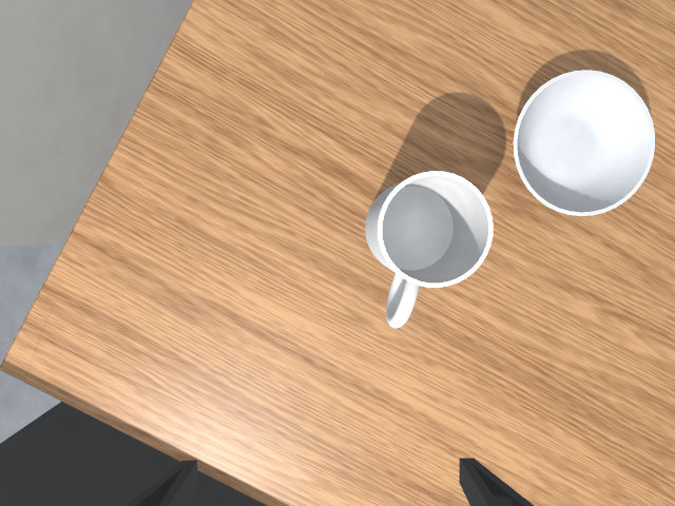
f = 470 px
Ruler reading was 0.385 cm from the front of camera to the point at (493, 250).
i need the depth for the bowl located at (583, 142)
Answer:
around 0.378 meters
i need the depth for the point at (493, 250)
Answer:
0.385 cm can't be right. It looks like about 0.385 meters.
